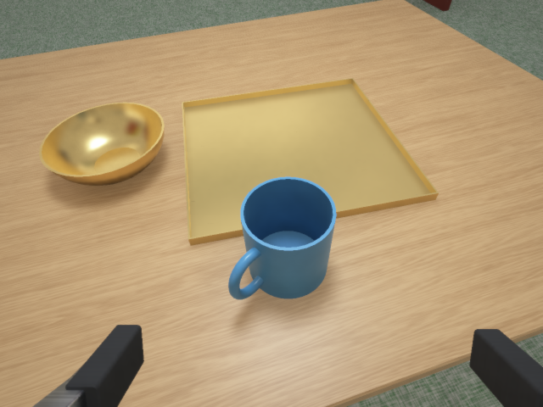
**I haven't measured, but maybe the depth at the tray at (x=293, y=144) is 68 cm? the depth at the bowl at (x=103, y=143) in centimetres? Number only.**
50.5

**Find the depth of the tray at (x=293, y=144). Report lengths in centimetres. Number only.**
49.6

